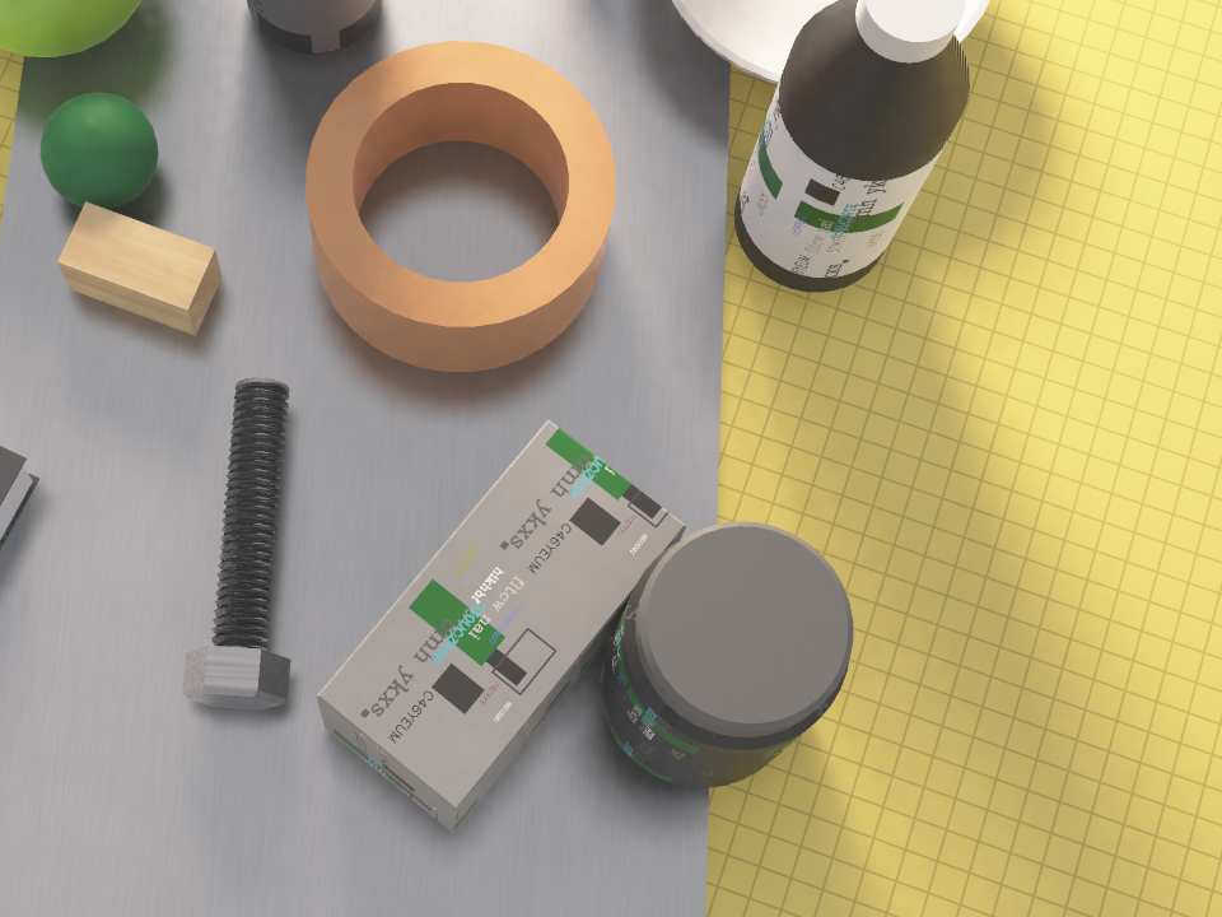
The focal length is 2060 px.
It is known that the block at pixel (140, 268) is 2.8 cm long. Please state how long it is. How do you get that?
Physical span = 2.8 cm, as given
So the length is 2.8 cm.
